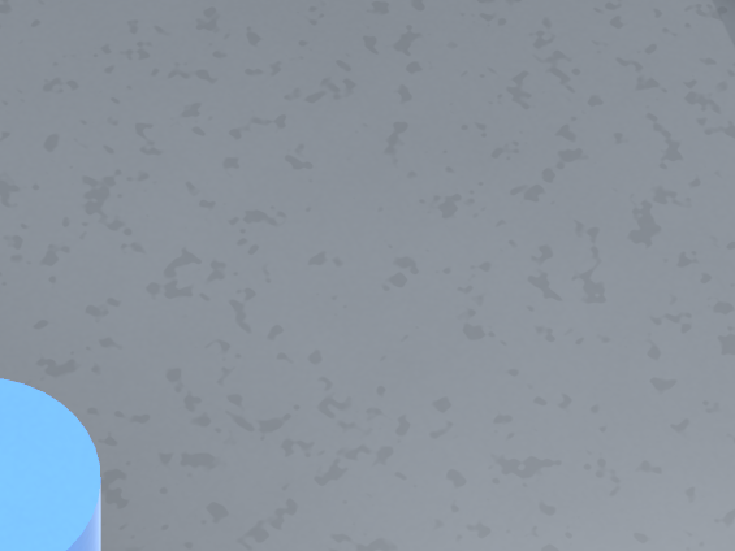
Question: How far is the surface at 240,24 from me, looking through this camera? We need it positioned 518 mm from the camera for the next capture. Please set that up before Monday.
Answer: 442 mm.

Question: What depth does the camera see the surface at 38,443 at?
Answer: 373 mm.

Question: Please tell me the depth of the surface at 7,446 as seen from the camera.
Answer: 372 mm.

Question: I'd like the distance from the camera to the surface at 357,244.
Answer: 424 mm.

